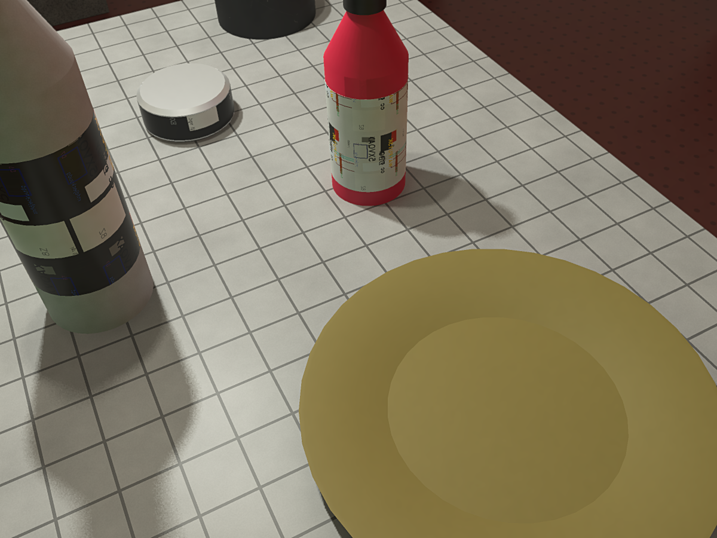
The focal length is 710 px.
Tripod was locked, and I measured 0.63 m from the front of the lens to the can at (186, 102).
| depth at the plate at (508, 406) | 0.44 m |
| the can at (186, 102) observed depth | 0.63 m |
